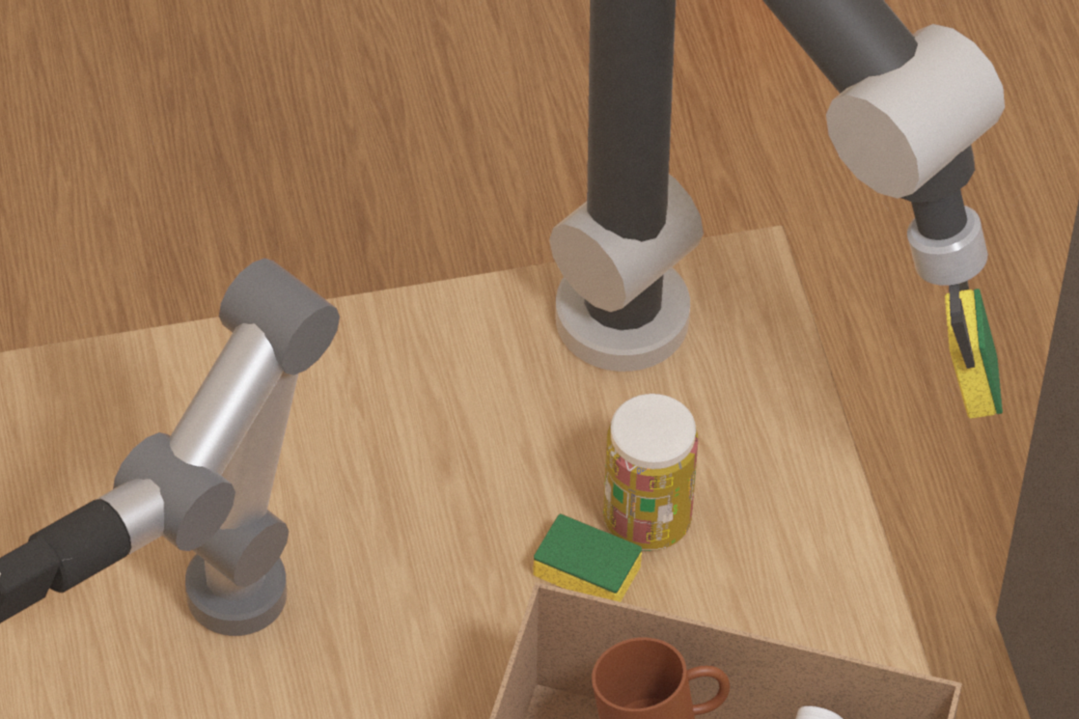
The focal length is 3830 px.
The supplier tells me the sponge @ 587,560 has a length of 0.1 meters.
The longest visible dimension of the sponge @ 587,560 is 0.1 meters.
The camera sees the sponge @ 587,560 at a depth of 3.84 meters.
